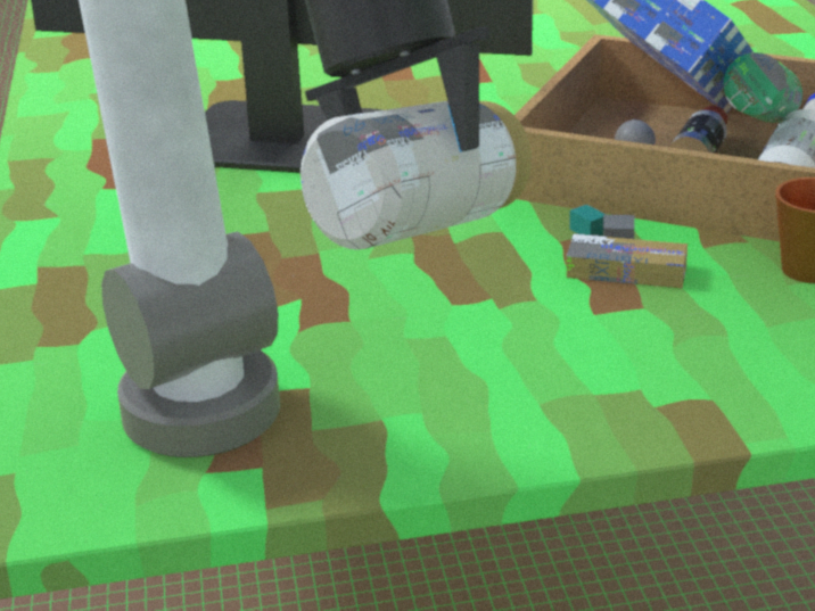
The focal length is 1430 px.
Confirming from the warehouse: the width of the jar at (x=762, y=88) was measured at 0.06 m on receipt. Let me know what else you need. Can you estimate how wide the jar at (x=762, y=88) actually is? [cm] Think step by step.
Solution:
Actual size = 6.0 cm (given)
No estimate is needed, so the answer is 6.0 cm.
